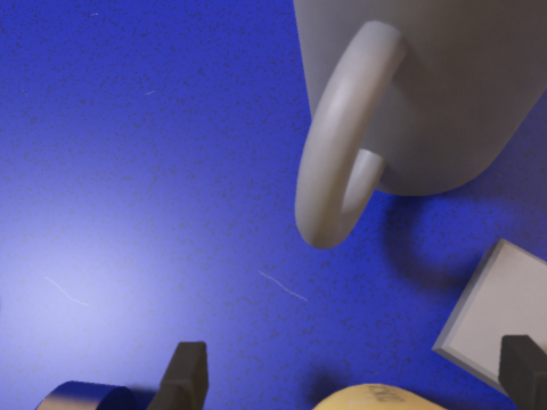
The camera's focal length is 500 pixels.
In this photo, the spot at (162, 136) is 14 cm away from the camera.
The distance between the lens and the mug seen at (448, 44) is 6.5 cm.
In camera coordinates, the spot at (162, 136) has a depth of 14 cm.
